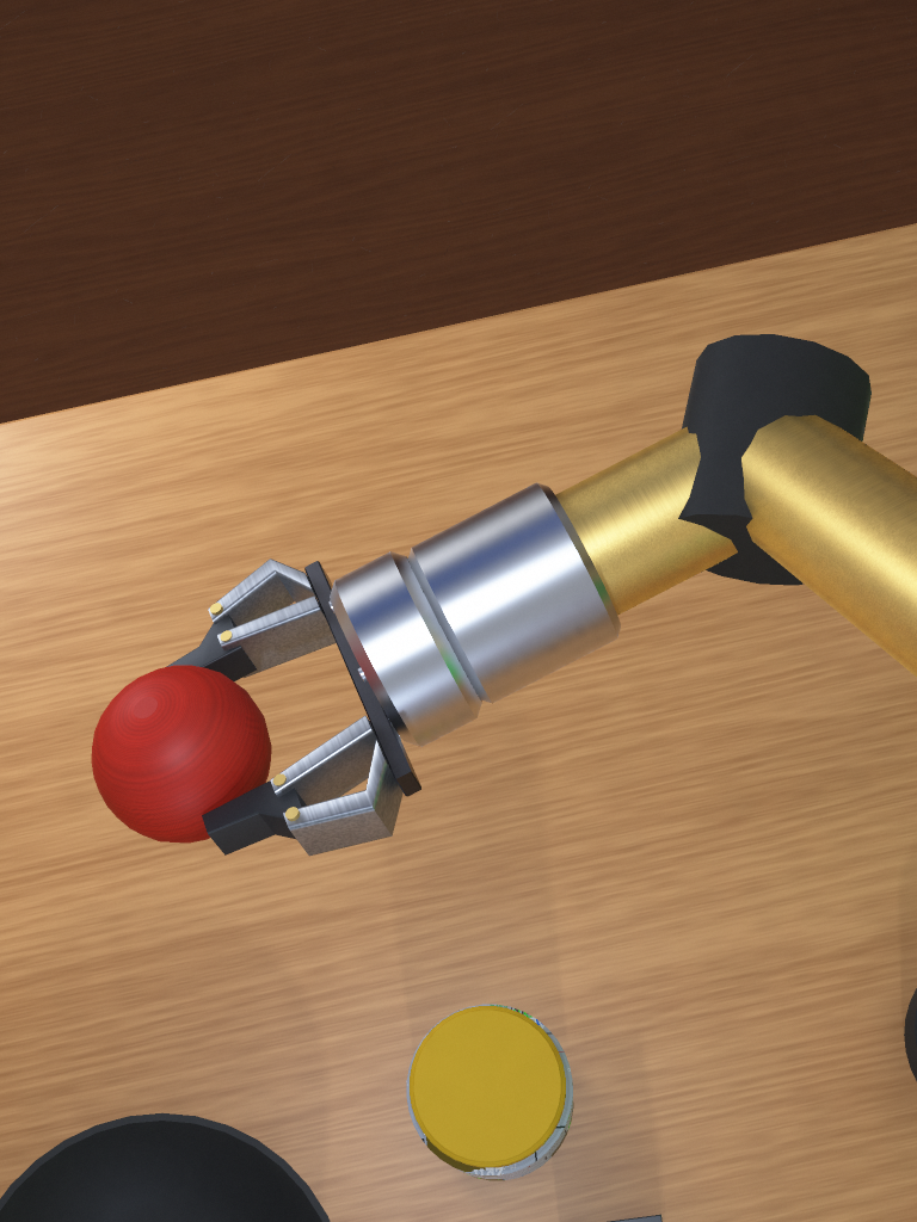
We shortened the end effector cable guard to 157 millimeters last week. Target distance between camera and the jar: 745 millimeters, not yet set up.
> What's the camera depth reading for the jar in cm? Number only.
73.2
